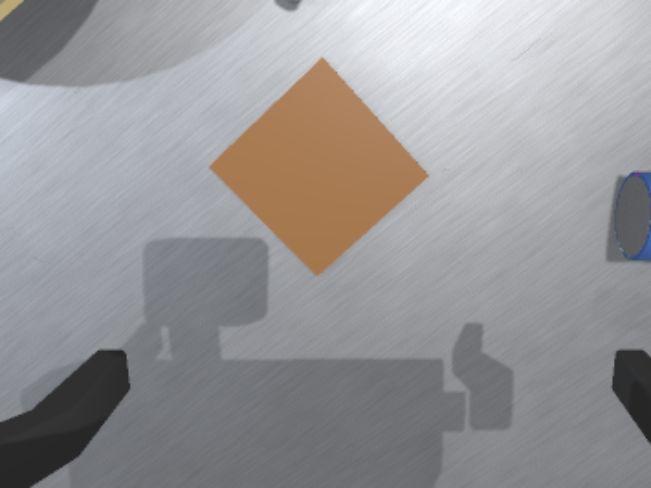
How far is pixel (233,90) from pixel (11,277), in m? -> 0.115 m
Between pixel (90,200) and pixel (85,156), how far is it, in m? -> 0.017 m
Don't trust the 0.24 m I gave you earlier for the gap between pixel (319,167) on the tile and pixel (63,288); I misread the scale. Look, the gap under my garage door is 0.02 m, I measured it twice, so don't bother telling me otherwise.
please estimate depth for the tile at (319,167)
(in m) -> 0.252 m
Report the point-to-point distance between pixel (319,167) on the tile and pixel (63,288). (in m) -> 0.113 m
